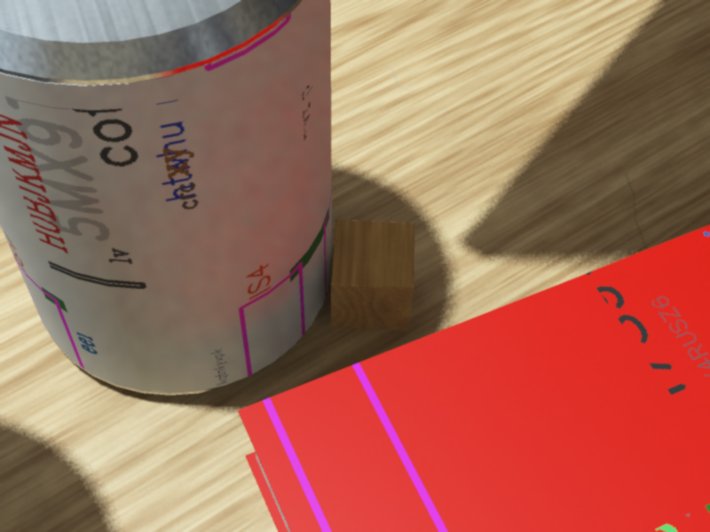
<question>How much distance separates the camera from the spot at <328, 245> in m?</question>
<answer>Approximately 0.249m.</answer>
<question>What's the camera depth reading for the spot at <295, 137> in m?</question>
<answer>Maybe 0.198m.</answer>
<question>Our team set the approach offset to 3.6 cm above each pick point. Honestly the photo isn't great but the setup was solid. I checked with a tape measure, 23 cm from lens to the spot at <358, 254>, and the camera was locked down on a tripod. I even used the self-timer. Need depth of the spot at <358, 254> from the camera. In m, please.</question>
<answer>The stated value is 0.23m.</answer>
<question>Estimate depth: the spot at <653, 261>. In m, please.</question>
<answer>Depth: 0.225m.</answer>
